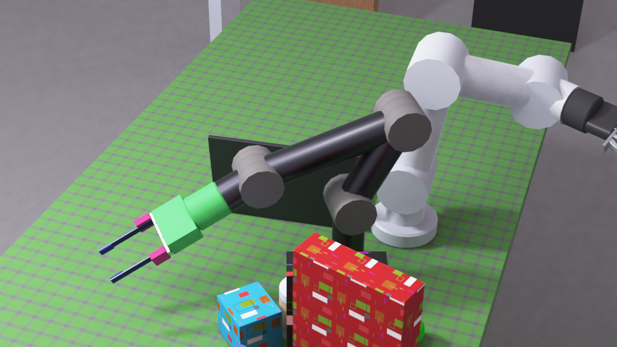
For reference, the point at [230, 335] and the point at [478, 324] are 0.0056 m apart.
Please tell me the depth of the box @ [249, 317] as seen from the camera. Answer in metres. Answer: approx. 1.66 m
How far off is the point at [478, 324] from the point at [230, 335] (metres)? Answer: 0.0056 m can't be right. It looks like about 0.45 m.
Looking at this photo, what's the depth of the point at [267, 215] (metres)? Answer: approx. 2.03 m
